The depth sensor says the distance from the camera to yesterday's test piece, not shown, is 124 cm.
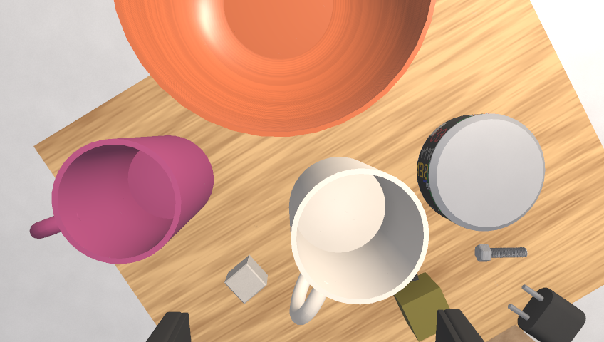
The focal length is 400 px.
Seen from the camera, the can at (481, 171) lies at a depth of 28 cm.
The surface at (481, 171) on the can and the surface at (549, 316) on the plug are 13 cm apart.
